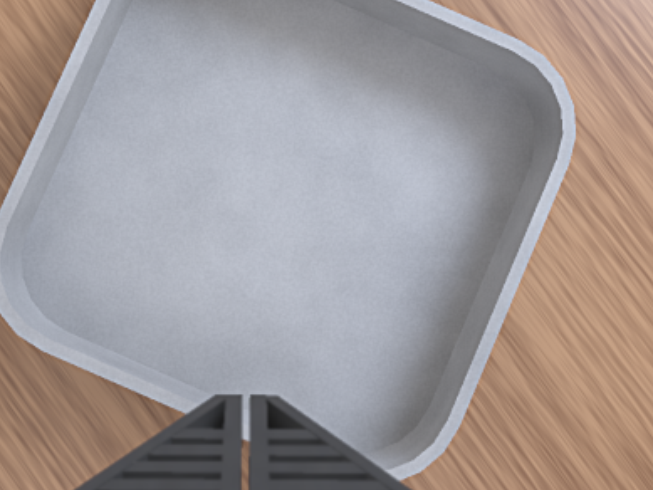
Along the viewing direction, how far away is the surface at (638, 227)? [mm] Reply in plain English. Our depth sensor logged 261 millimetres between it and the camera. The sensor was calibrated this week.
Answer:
It's 261 millimetres, as stated.
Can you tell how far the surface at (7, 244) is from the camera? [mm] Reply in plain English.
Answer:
It's 226 millimetres away.
